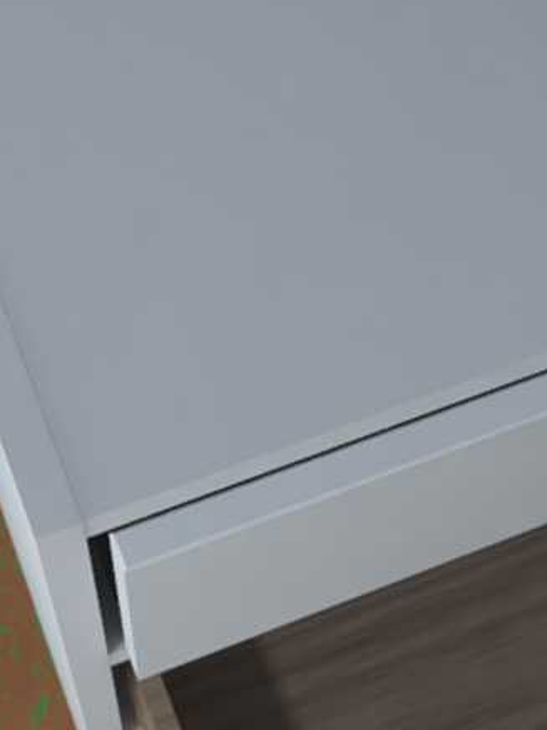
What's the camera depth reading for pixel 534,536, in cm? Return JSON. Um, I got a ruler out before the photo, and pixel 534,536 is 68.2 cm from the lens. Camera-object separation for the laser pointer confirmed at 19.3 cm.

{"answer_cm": 68.2}

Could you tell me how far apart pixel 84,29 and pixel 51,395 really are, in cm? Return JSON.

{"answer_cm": 12.2}

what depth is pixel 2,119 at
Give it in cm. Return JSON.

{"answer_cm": 46.2}

